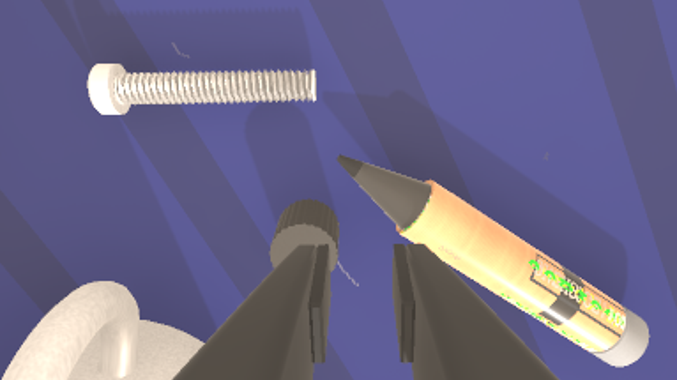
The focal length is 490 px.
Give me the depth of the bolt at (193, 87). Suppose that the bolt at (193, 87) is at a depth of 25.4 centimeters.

25.4 centimeters

